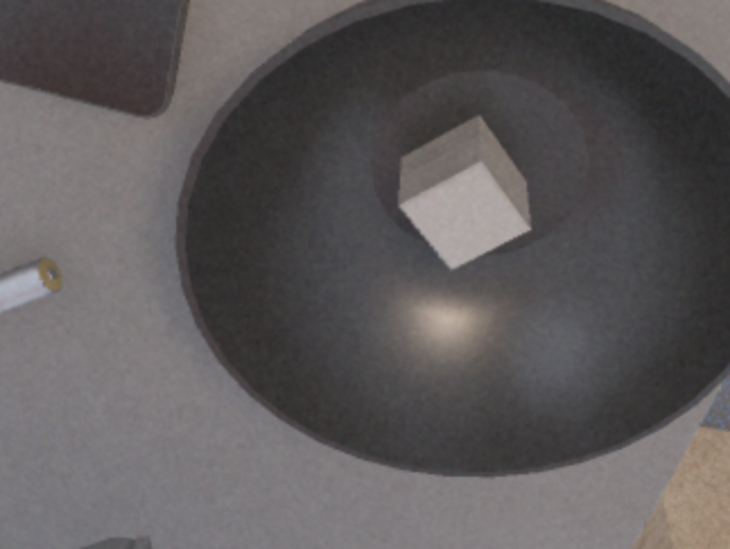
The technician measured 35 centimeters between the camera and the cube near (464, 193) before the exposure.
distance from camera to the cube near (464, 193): 35 centimeters.
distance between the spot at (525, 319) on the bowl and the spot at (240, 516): 18.6 centimeters.
